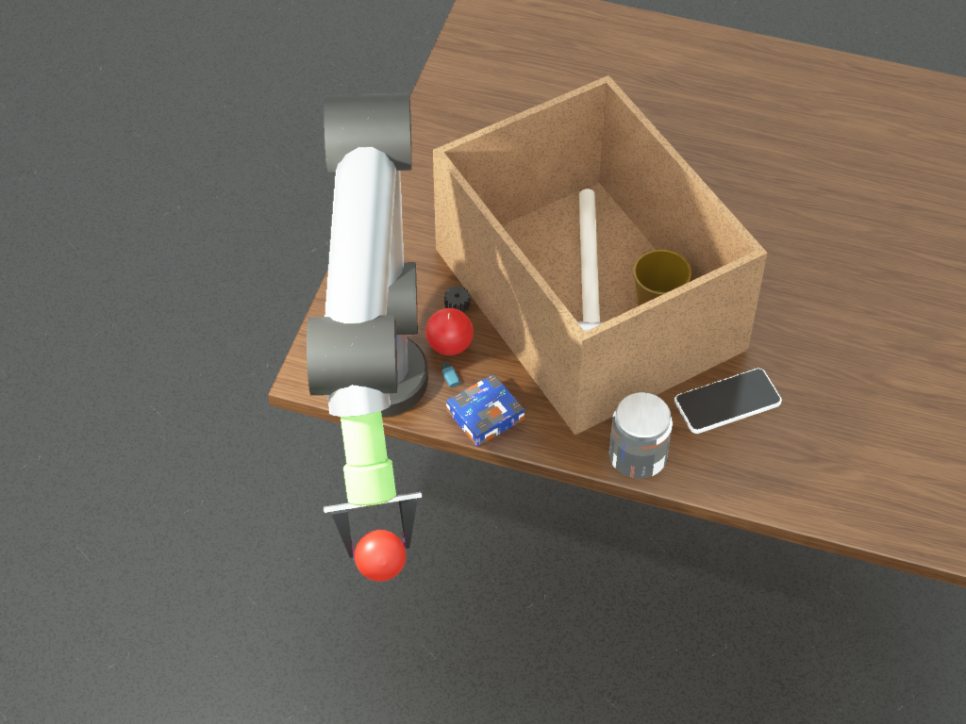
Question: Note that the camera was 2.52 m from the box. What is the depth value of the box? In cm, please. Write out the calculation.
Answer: Depth = 252.0 cm (from the question)
Answer: 252.0 cm
